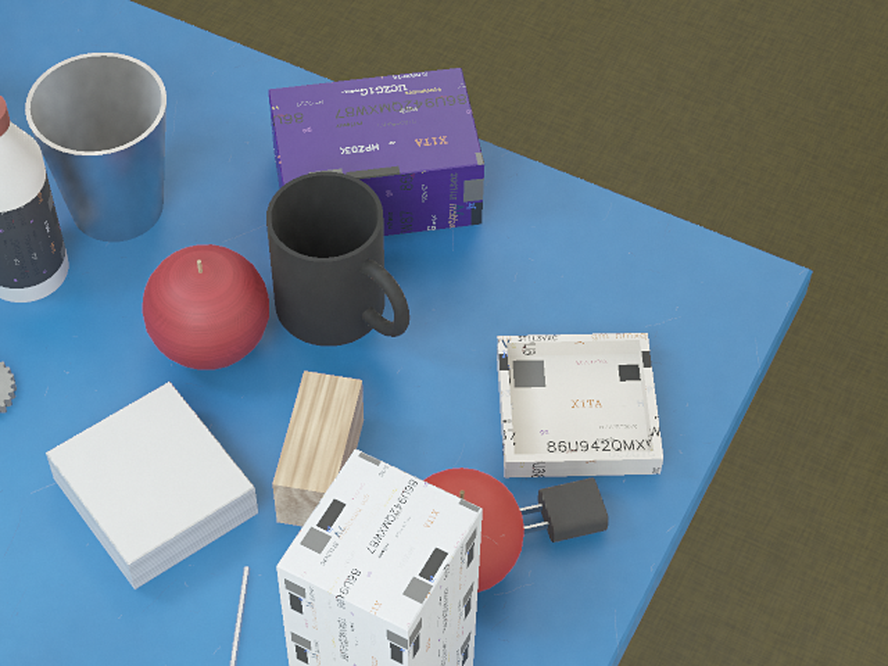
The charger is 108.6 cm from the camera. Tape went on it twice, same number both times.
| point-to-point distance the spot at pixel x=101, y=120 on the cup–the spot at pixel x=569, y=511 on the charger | 41.8 cm. |
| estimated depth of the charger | 108.6 cm. |
